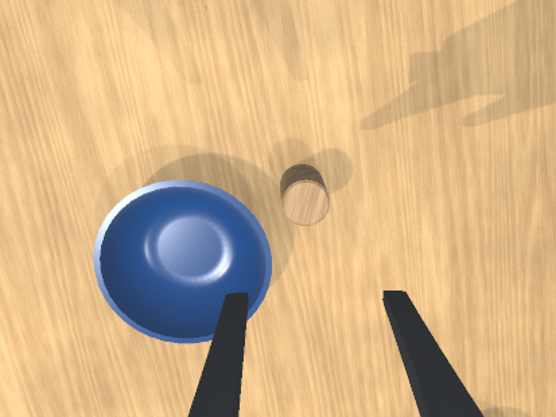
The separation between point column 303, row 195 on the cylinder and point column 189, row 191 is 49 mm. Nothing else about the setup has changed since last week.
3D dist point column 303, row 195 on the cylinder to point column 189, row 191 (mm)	49
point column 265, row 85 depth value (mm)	218
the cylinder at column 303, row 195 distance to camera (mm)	206
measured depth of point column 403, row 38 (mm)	213
